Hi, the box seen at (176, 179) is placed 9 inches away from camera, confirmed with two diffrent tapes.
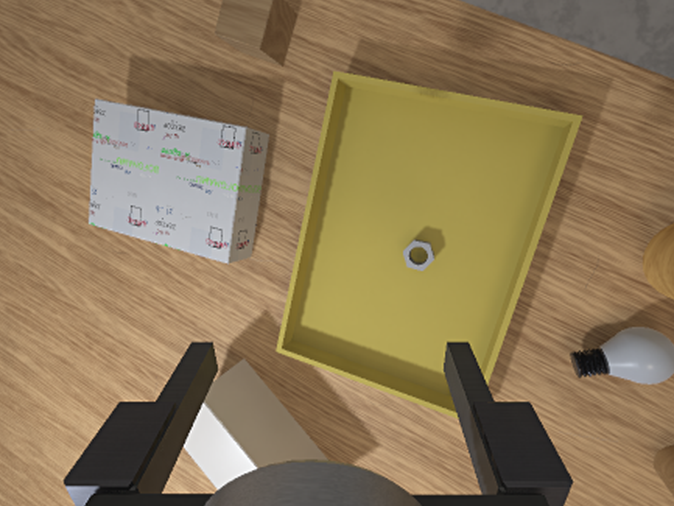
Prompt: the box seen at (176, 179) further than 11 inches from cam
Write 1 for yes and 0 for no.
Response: 0

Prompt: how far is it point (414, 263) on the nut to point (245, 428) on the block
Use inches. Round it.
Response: Approximately 5 inches.

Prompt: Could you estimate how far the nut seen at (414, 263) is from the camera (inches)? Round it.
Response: Approximately 8 inches.

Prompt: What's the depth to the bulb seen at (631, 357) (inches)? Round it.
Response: Approximately 7 inches.

